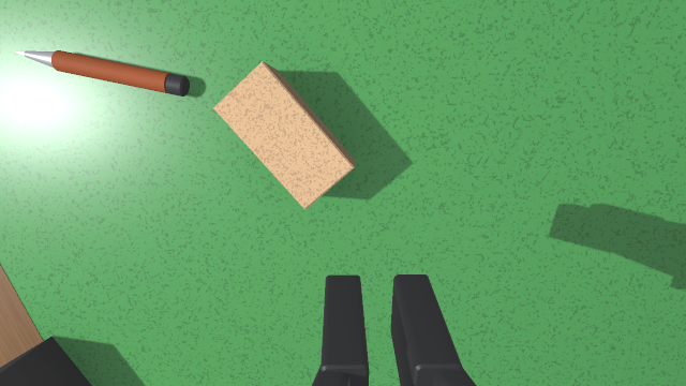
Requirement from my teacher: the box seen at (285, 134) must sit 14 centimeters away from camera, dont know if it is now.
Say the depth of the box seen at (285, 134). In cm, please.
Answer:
Approximately 18.4 centimeters.
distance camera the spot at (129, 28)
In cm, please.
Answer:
Approximately 21.2 centimeters.
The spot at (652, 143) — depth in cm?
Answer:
Approximately 21.5 centimeters.
